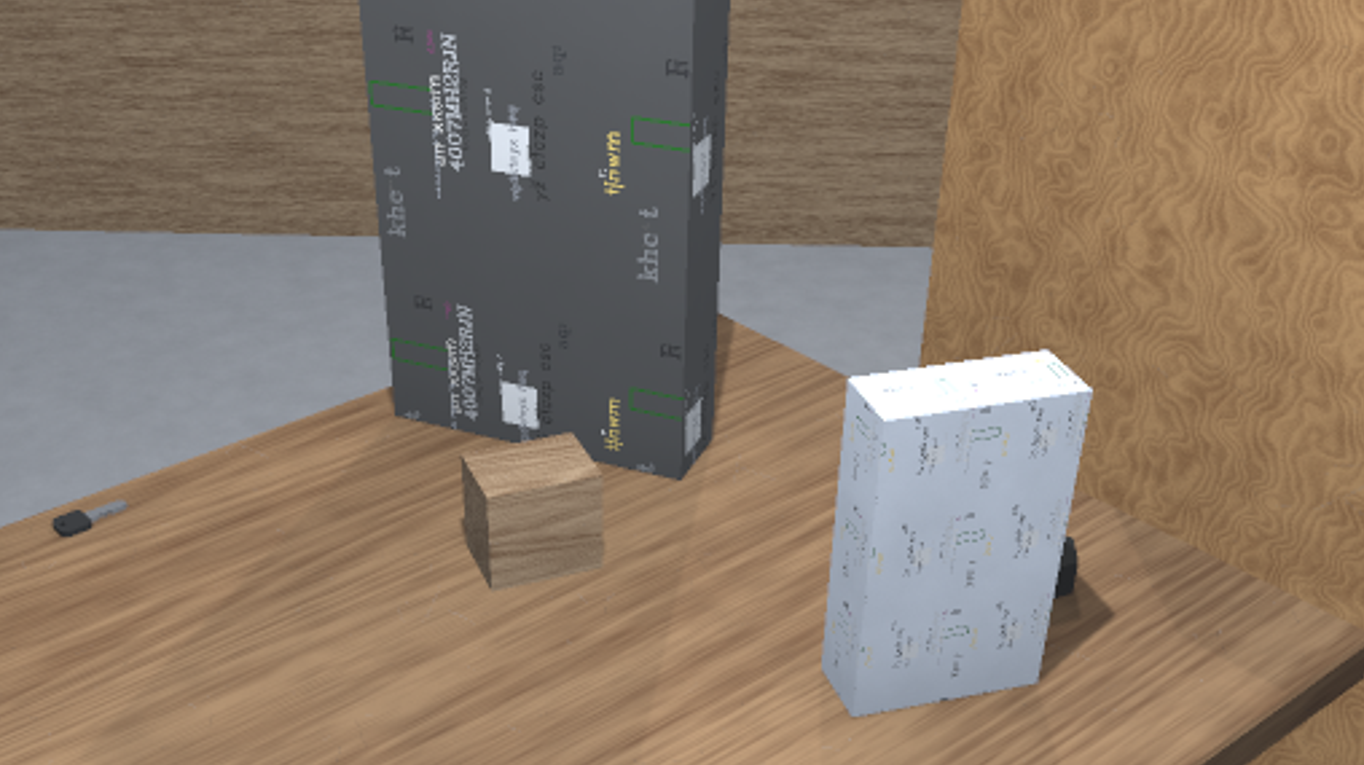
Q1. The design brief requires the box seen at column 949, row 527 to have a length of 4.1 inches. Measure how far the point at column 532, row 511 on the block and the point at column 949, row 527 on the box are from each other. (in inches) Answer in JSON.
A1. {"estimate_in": 8.8}

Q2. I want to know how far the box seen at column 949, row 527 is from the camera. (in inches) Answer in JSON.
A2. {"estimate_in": 27.7}

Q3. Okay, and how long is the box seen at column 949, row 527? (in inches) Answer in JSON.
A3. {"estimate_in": 6.5}

